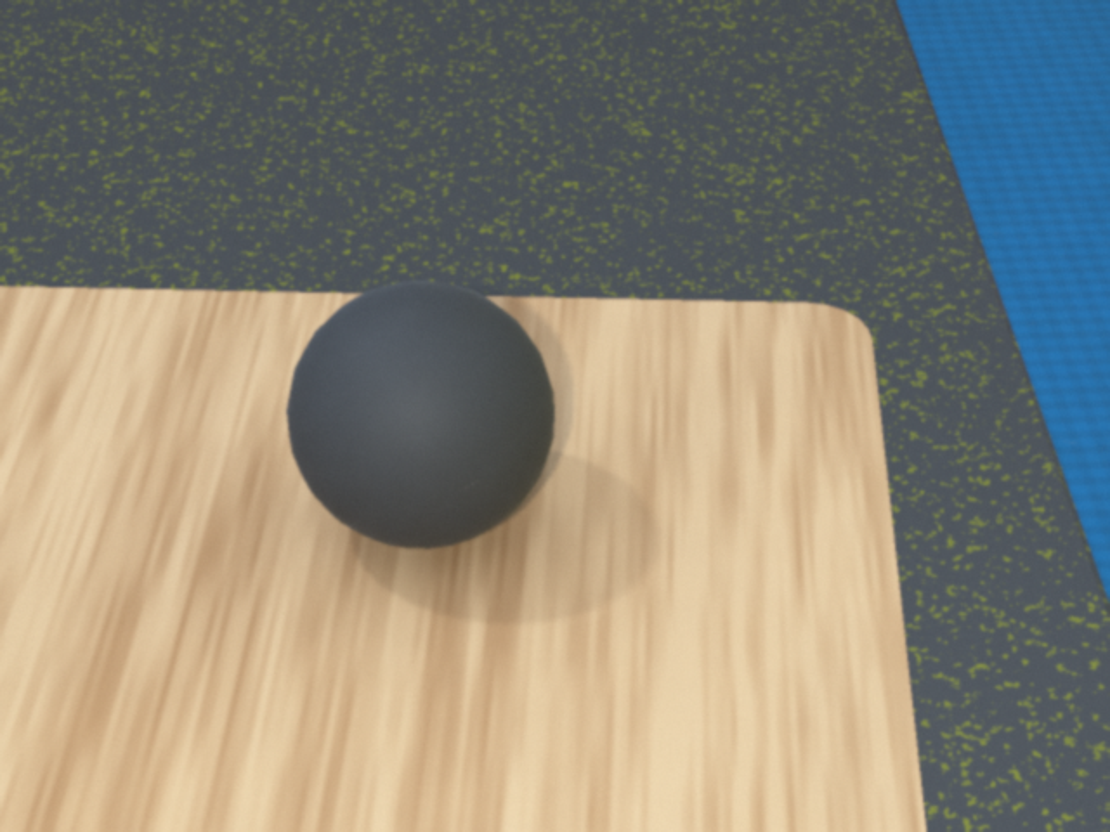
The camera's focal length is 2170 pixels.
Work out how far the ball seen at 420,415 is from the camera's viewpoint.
Around 17 inches.
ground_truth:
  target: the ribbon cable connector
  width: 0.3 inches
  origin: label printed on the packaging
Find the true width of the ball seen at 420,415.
Around 2.2 inches.
